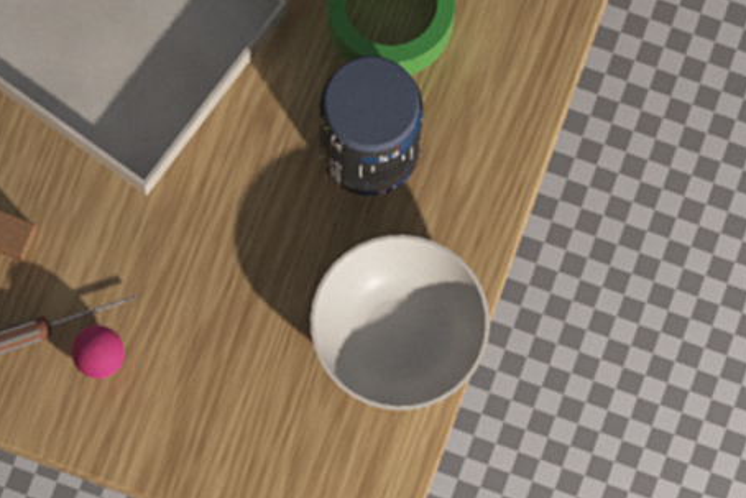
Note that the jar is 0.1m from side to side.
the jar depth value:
5.18m.
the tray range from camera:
5.41m.
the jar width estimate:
0.1m.
